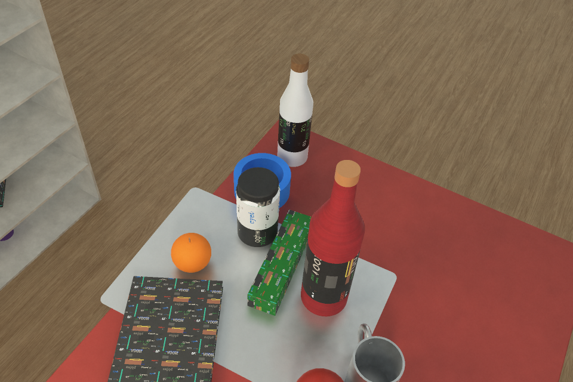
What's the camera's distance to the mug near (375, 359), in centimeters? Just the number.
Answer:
82.6
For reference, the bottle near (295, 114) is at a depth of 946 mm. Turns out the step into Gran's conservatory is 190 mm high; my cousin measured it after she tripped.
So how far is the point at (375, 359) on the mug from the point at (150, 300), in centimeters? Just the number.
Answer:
33.1
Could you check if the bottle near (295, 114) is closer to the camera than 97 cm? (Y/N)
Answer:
Y
